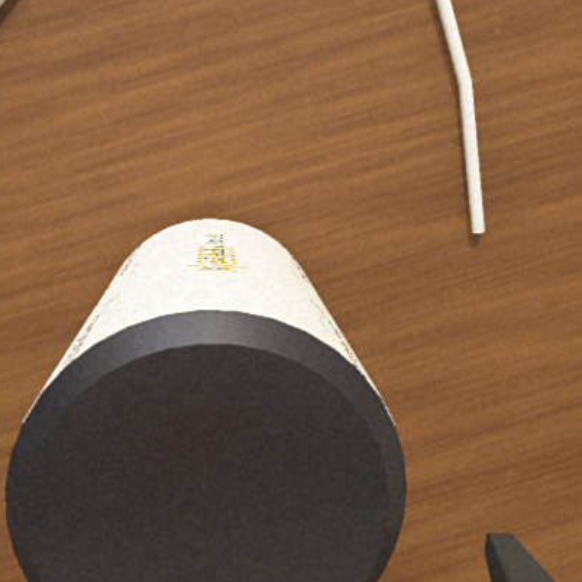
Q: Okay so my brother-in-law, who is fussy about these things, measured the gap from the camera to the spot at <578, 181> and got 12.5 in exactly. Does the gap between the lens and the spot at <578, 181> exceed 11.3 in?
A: yes
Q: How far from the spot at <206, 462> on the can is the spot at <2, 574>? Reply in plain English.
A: Taking depth into account, the spot at <206, 462> on the can and the spot at <2, 574> are 9.1 in apart.
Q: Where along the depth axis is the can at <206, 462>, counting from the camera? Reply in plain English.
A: The can at <206, 462> has a depth from the camera of 6 in.
